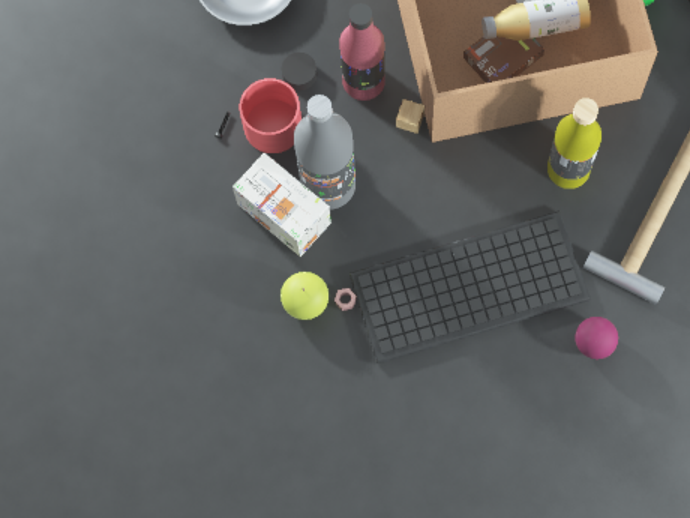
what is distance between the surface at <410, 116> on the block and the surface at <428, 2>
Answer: Estimated: 0.19 m.
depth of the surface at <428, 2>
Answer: About 2.47 m from the camera.
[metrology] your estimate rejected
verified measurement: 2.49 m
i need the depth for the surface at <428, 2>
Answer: 2.49 m from the camera.
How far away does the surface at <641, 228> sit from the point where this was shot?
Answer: 2.37 m.
